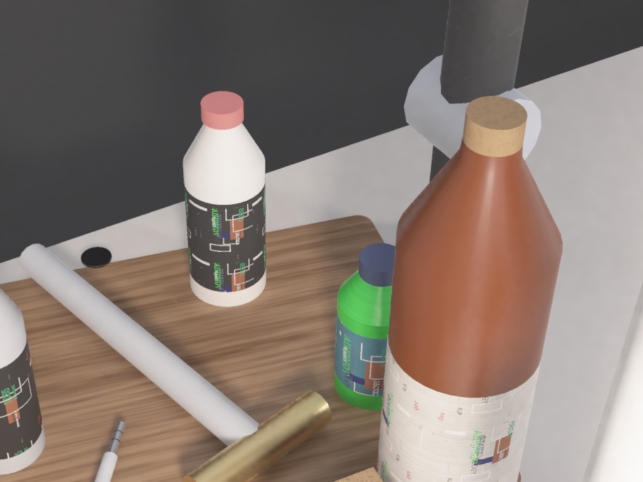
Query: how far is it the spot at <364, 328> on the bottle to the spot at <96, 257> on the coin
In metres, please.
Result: 0.272
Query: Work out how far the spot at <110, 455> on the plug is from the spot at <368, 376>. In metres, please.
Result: 0.183
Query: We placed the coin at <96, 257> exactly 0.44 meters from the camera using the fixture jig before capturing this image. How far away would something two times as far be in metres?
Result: 0.88
